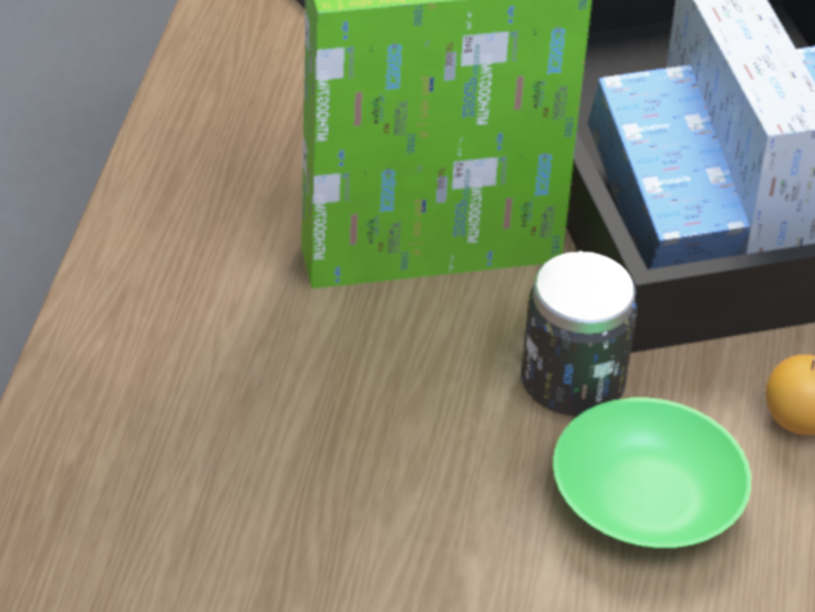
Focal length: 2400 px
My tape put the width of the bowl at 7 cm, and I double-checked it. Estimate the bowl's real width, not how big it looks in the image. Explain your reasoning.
Real span = 7.0 cm (your figure)
Answer: 7.0 cm
